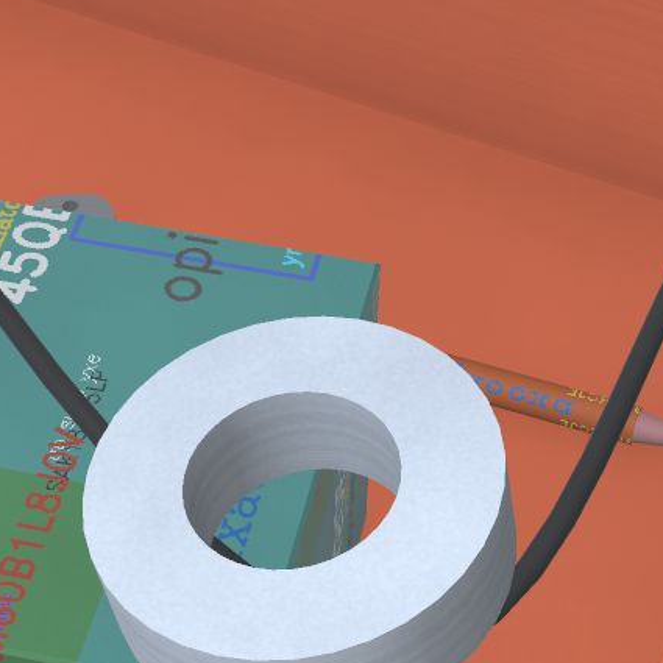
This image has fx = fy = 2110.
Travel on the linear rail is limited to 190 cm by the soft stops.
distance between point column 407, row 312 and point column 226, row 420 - 18.7 cm
